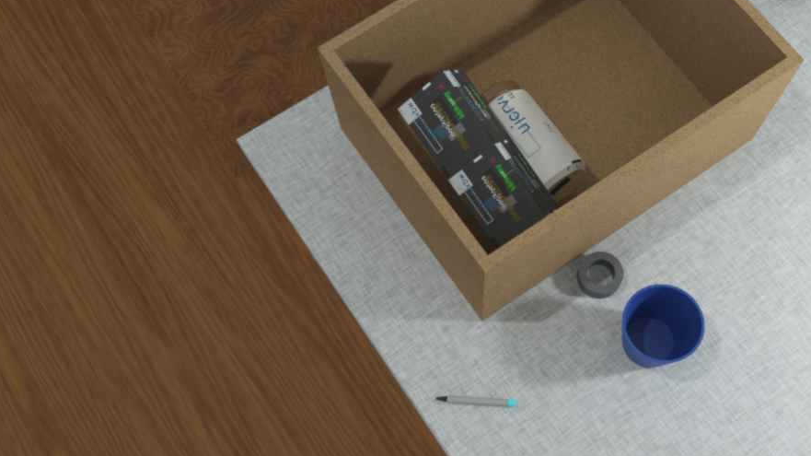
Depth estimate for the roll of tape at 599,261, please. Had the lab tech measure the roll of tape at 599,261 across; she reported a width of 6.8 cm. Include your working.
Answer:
Physical size ~ 6.8 cm (your figure)
Endpoints: (577, 274), (622, 274)
Apparent size = 622 - 577 = 45 px
Focal length ~ 860 px
Distance = focal length * physical size / apparent size = 860 * 6.8 / 45 = 130.0 cm
